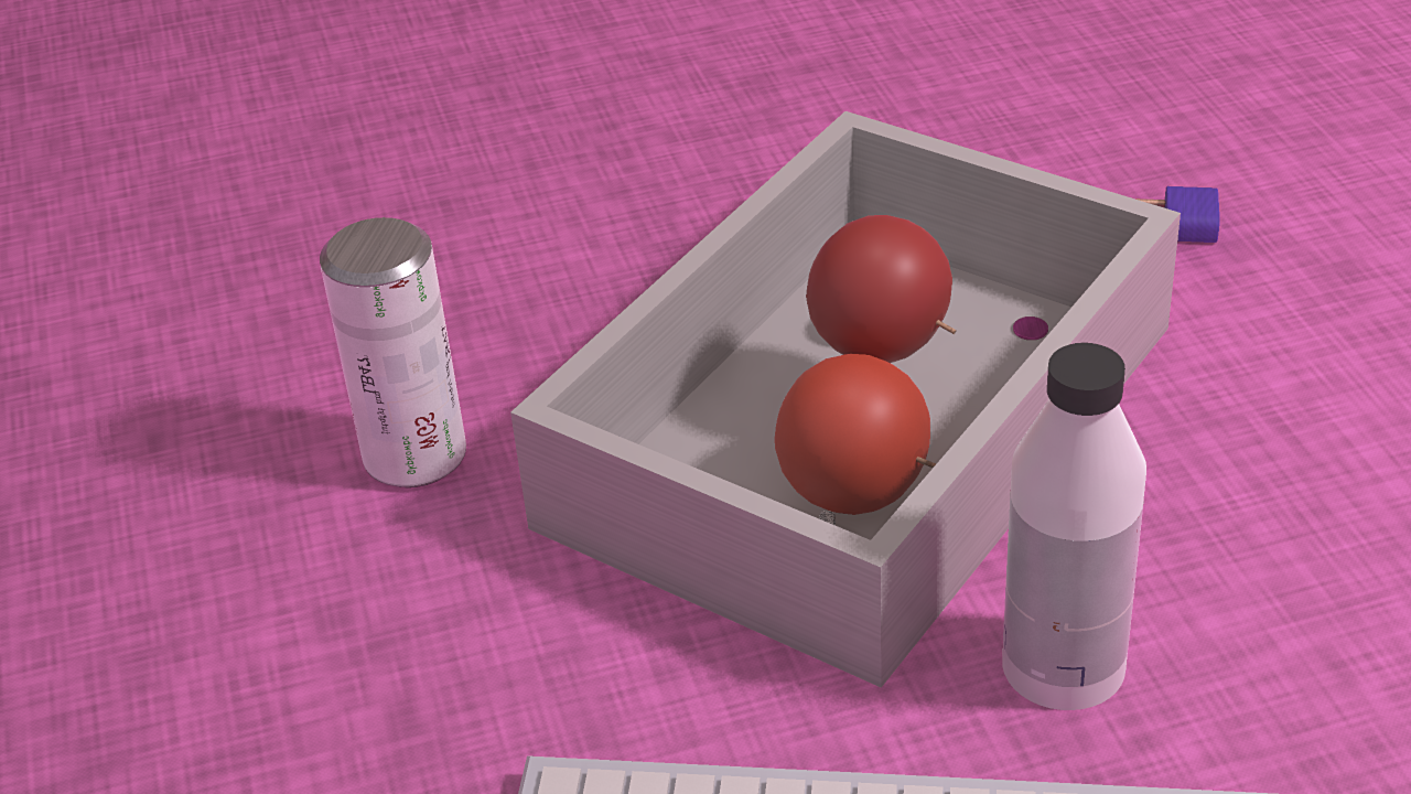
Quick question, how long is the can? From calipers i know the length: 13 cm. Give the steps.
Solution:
Real span ≈ 13.0 cm (from the question)
So the length is 13.0 cm.
